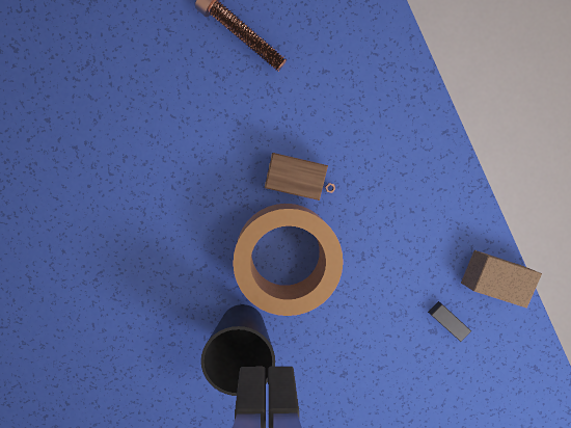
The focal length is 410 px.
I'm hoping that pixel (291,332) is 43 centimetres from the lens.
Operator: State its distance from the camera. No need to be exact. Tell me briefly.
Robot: Somewhere near 47 centimetres.
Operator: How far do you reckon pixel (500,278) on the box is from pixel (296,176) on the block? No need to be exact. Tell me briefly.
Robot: roughly 25 centimetres
